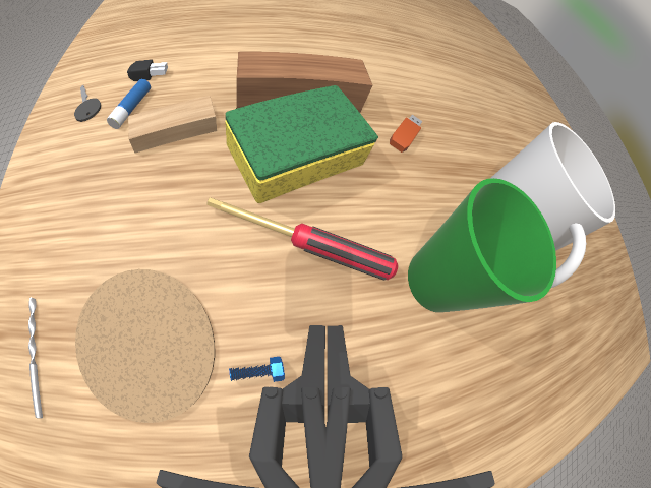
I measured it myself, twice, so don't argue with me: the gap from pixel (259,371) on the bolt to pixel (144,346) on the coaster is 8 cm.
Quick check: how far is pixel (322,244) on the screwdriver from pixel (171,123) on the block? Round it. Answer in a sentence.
The straight-line distance between pixel (322,244) on the screwdriver and pixel (171,123) on the block is 16 cm.

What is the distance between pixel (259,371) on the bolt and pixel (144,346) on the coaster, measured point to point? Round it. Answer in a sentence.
The segment joining pixel (259,371) on the bolt and pixel (144,346) on the coaster has a length of 8 cm.

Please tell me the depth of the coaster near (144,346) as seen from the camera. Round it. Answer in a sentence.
Seen from the camera, the coaster near (144,346) lies at a depth of 17 cm.

